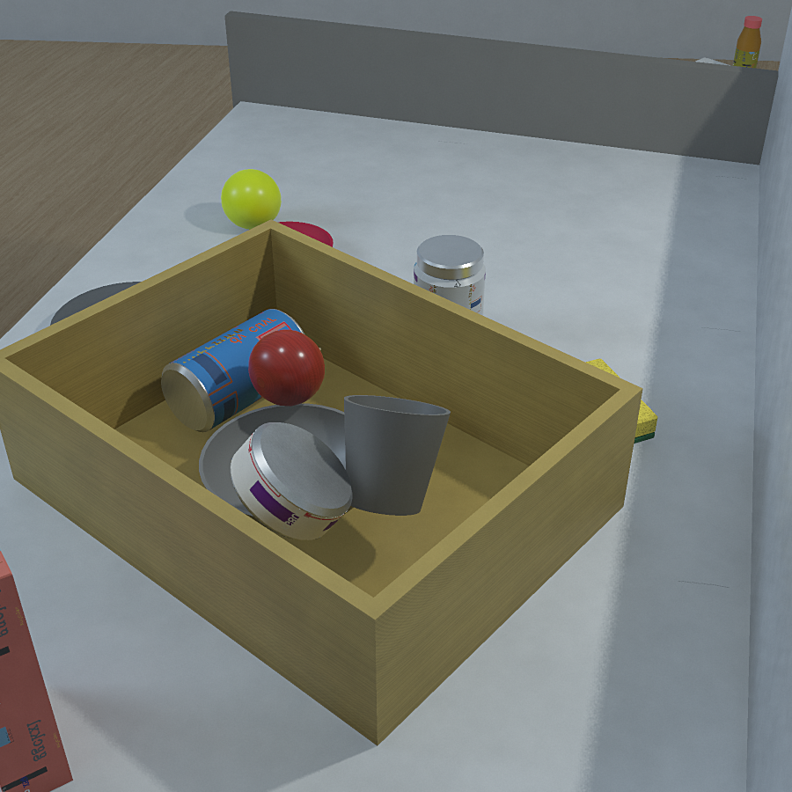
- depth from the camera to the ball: 121.6 cm
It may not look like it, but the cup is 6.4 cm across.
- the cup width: 6.4 cm
